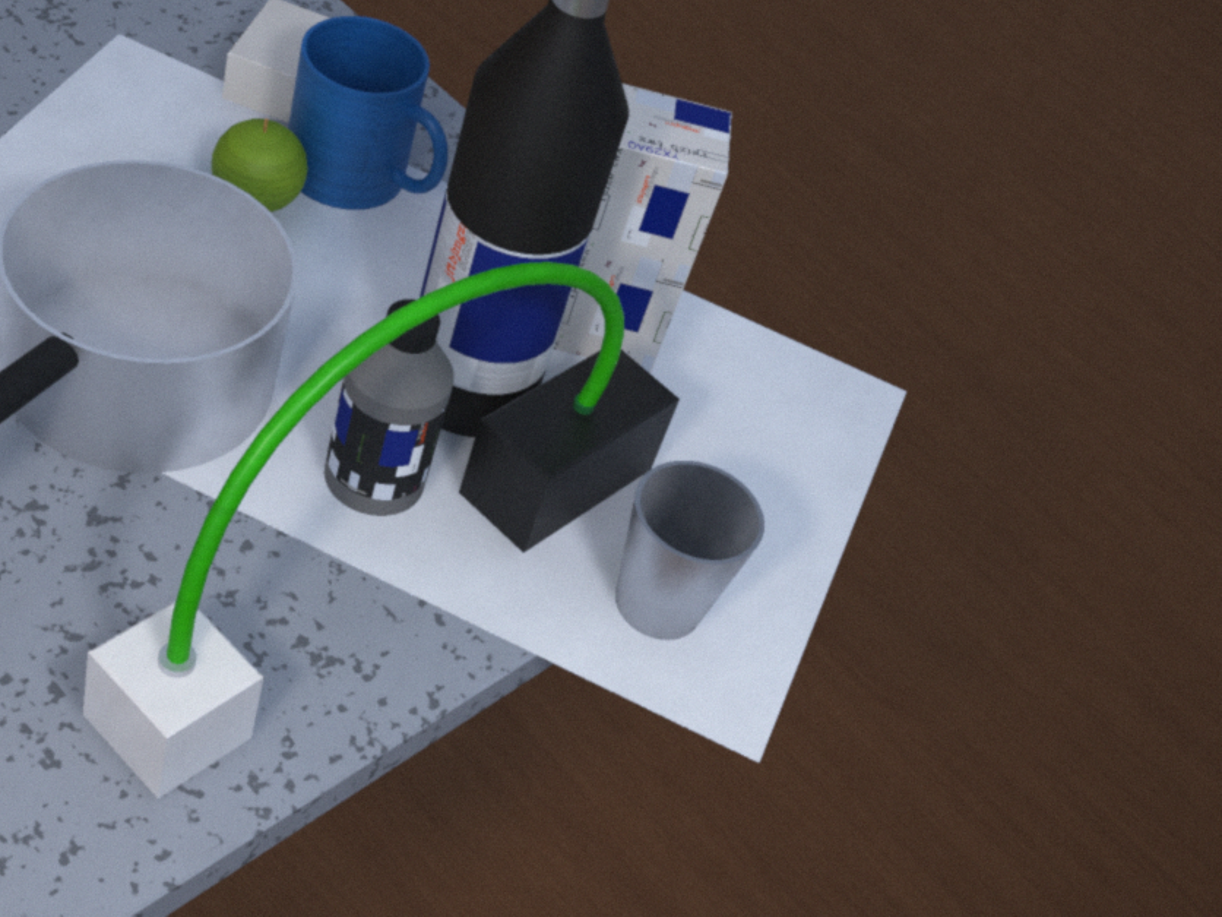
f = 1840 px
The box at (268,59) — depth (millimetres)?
1295
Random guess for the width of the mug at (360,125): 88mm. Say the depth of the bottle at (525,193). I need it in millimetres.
1008
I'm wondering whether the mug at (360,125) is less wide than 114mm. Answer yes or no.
yes
